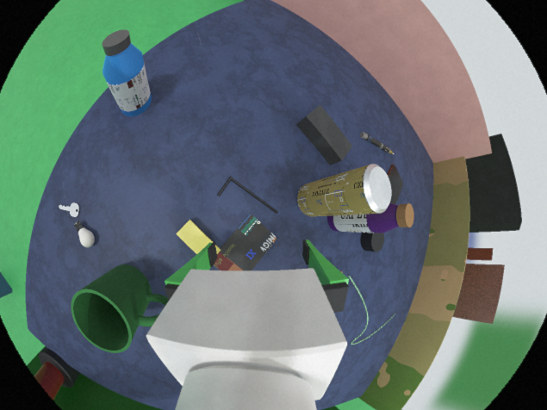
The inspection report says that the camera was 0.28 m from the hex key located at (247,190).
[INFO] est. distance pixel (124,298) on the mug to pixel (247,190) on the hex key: 0.224 m
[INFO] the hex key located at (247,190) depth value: 0.28 m
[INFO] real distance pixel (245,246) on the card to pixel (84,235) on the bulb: 0.249 m
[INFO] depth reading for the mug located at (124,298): 0.126 m
